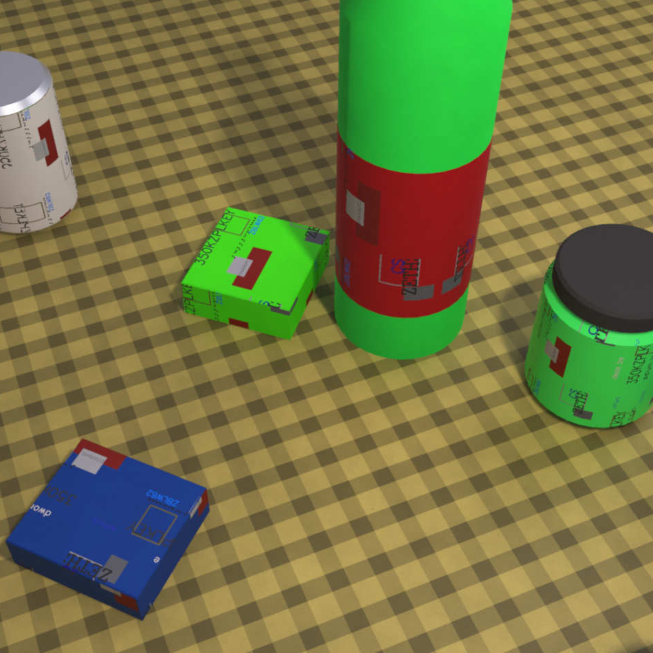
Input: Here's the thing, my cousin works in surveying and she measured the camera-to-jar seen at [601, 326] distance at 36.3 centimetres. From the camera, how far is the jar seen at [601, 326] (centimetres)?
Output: 36.3 centimetres
